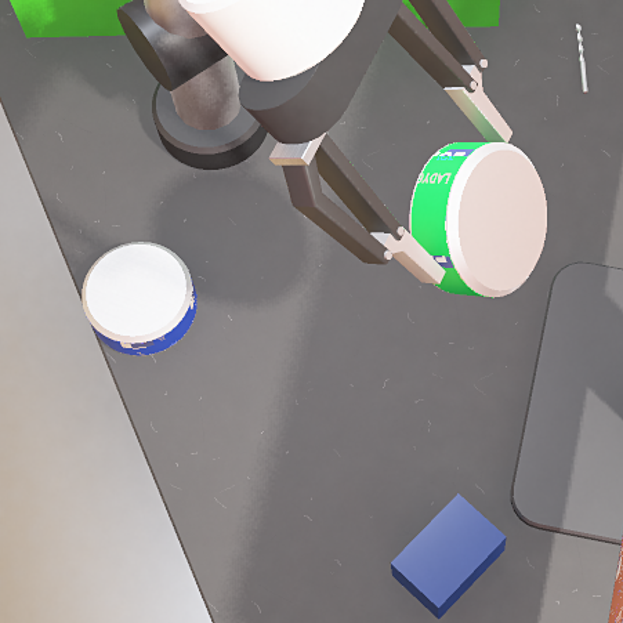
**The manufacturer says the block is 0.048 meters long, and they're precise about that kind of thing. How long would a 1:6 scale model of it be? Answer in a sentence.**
That would be 0.008 meters.

